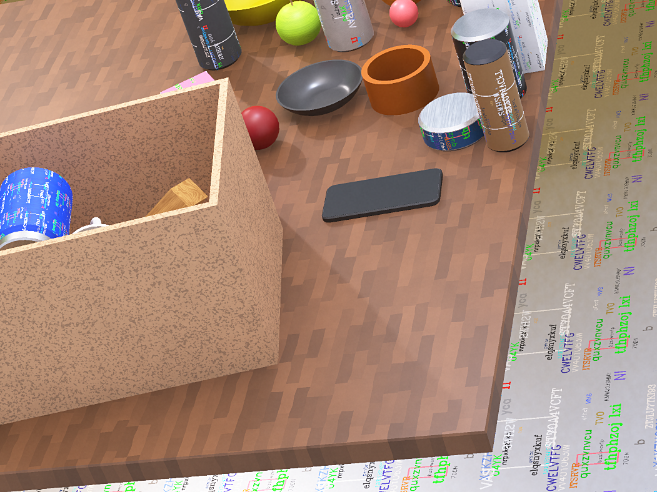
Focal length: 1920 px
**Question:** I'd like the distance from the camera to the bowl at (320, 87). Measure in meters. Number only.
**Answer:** 2.56

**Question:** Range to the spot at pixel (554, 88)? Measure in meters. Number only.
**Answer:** 3.93

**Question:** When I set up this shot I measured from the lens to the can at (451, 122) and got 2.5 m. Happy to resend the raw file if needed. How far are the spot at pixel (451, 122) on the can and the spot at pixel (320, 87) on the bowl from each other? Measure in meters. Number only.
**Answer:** 0.3

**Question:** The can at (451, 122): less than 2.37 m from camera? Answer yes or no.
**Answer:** No.

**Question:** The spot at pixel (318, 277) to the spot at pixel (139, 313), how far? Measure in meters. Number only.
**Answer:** 0.26

